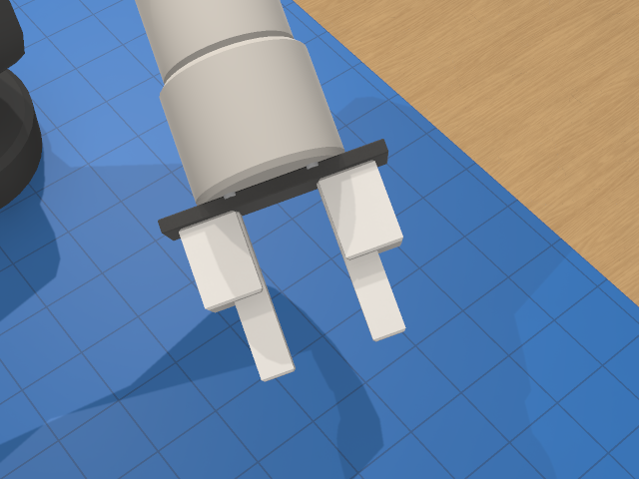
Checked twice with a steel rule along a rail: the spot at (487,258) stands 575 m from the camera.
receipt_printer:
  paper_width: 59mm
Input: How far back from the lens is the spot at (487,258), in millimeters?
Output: It looks closer to 575mm, so I'd double-check that 575 m.
